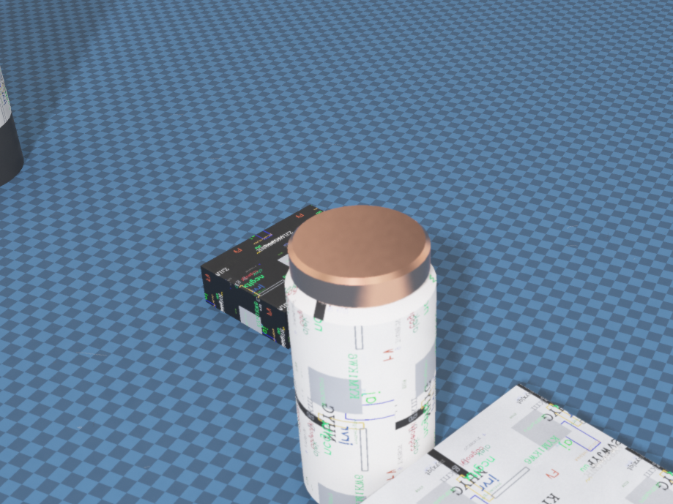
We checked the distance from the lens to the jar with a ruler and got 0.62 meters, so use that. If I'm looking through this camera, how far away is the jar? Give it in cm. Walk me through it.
Depth = 62.0 cm (your figure)
No estimate is needed, so the answer is 62.0 cm.
